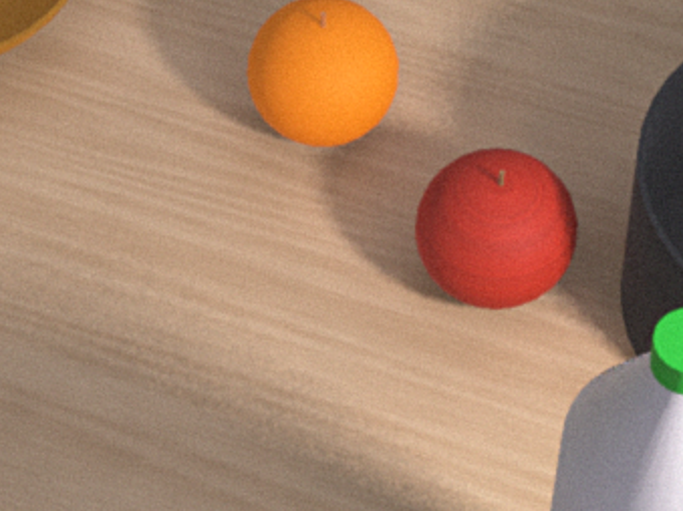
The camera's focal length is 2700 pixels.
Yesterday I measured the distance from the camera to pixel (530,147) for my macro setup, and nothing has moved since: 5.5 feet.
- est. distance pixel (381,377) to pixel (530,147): 0.6 feet
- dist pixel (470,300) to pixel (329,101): 0.5 feet
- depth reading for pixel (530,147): 5.5 feet
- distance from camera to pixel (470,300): 5.2 feet
